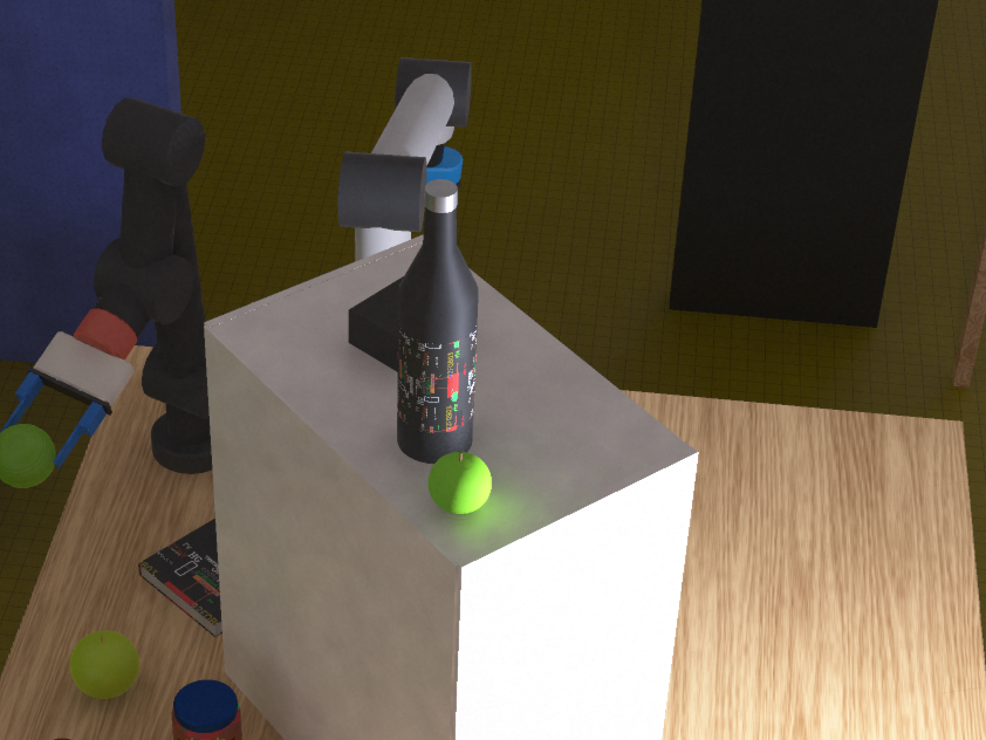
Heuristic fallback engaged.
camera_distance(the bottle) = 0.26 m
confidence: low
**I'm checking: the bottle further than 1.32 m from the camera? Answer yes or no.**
Yes

